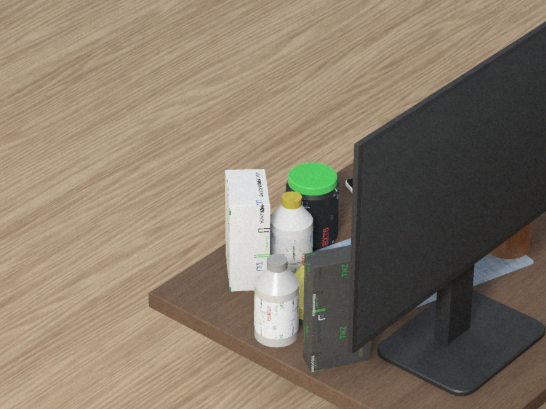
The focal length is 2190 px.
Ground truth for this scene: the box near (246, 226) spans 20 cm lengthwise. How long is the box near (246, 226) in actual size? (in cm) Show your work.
True size ~ 20.0 cm, as given
So the length is 20.0 cm.
